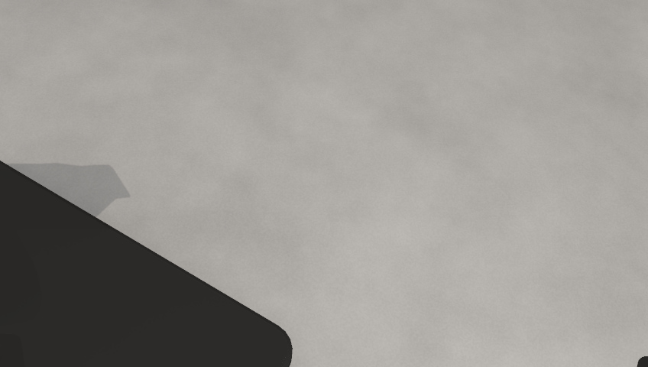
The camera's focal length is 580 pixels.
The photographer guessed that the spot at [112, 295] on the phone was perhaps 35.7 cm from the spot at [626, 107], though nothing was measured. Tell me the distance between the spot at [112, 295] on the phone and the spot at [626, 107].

25.6 cm

